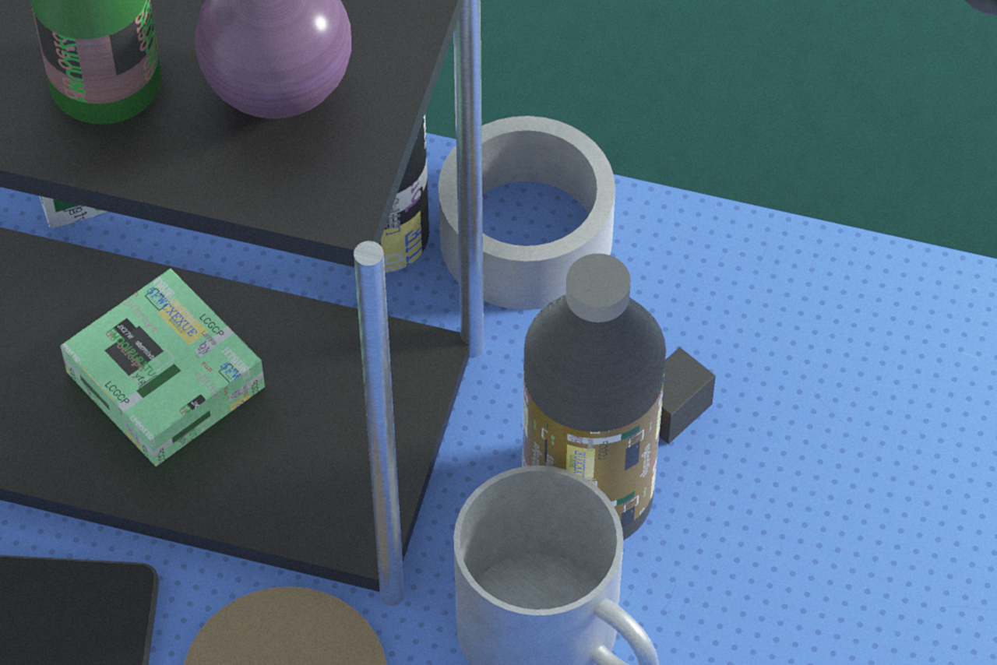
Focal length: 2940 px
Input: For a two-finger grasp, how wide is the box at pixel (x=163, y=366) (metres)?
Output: approx. 0.08 meters
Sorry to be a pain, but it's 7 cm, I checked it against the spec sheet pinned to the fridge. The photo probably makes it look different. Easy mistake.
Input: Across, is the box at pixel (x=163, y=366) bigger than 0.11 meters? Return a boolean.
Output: false
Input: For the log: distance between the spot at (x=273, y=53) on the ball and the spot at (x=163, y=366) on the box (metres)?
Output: approx. 0.31 meters
